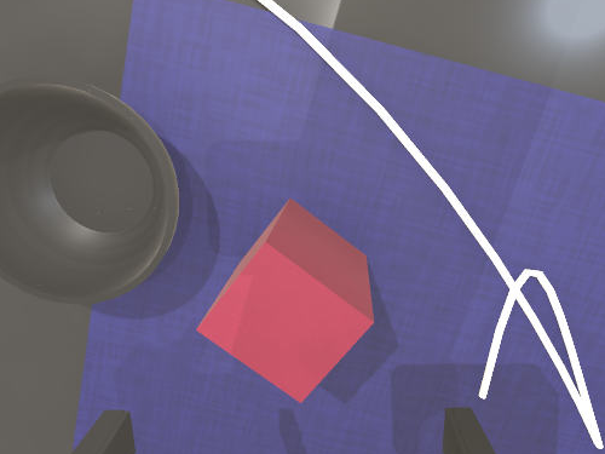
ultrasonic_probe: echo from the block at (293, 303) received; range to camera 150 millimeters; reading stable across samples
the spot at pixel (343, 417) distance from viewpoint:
237 millimeters
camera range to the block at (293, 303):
150 millimeters
